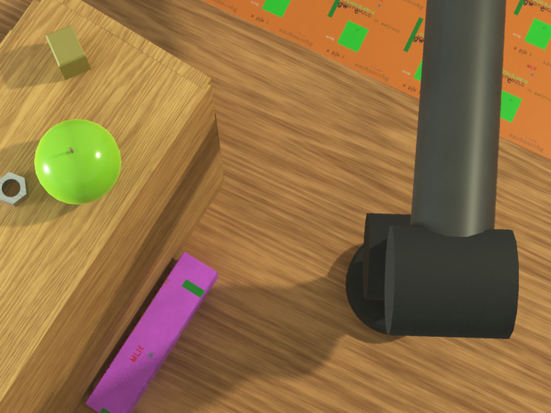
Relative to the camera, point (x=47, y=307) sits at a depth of 1.141 meters.
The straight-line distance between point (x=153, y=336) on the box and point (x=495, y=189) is 0.537 meters.
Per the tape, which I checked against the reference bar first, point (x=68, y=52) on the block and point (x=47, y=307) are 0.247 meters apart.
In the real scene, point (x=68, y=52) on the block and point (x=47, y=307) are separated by 0.247 meters, point to point.
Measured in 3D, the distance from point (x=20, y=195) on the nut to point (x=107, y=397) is 0.43 meters.
